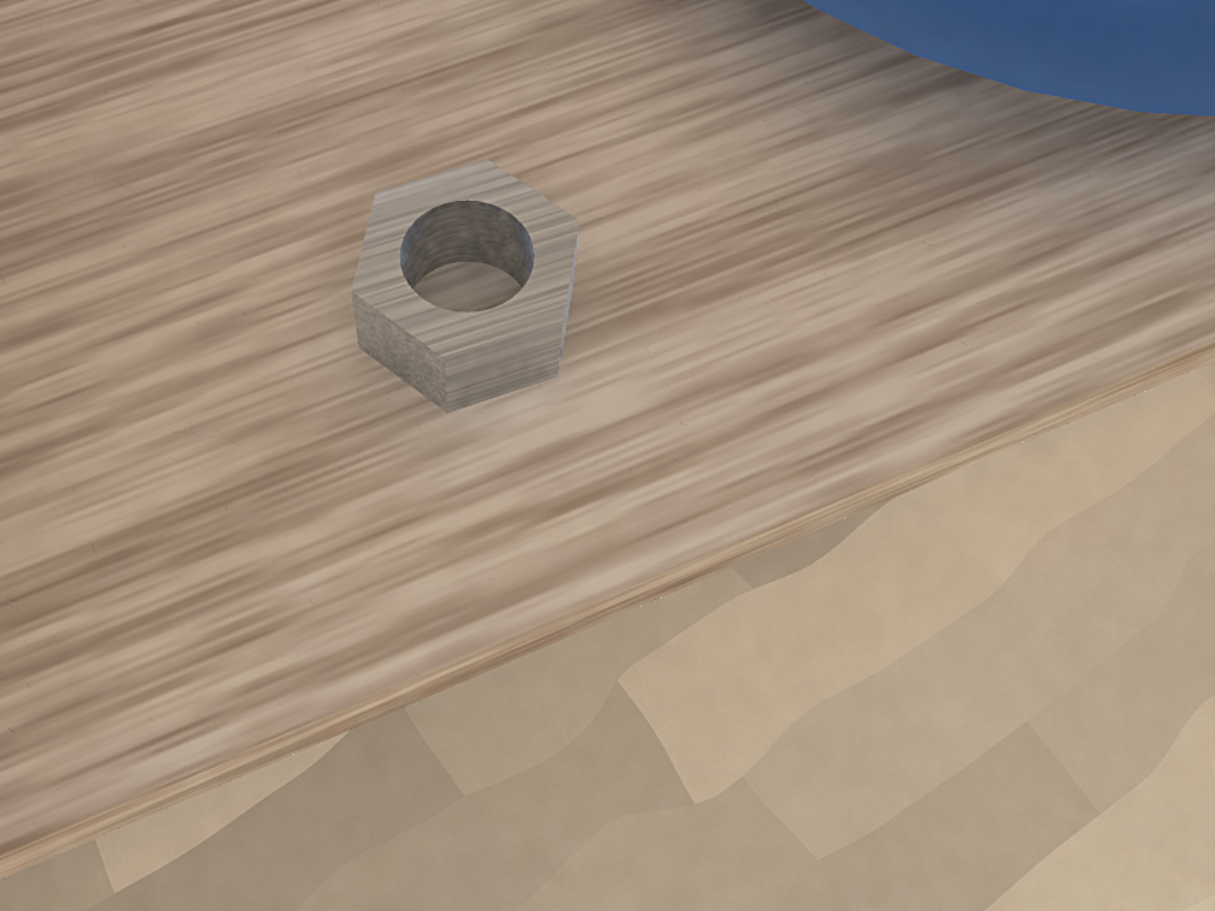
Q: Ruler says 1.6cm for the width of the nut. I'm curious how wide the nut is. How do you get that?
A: Actual size = 1.6 cm (given)
There's nothing to calculate: the width is 1.6 cm.
